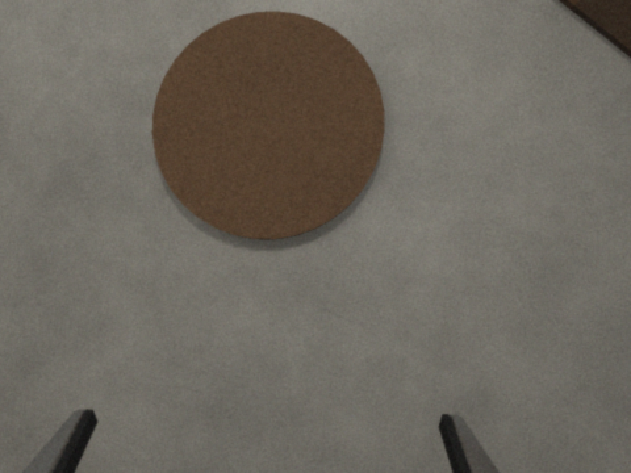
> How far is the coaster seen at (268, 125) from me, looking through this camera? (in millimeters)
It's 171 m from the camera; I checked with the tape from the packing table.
About 171 mm, going by the photo. Is 171 m a typo?
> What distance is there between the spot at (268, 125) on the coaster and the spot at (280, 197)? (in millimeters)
about 31 mm
